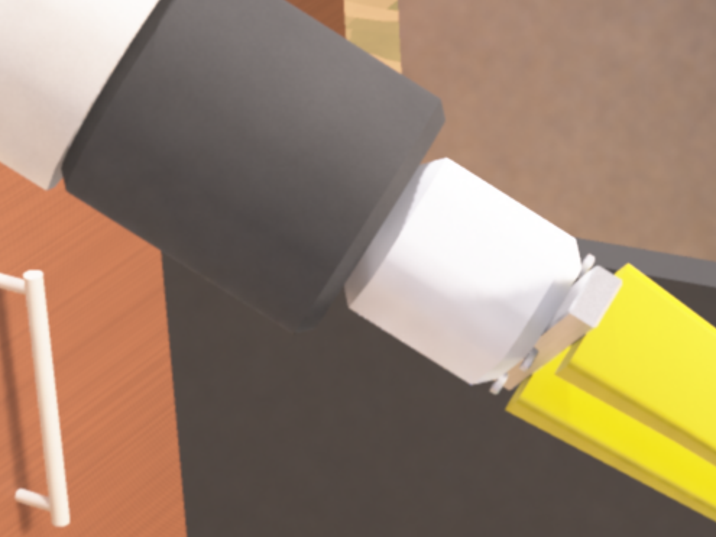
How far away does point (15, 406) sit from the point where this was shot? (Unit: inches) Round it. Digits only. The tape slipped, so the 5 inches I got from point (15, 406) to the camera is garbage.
76

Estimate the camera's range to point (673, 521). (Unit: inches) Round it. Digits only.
51

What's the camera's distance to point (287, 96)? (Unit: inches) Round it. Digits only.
24

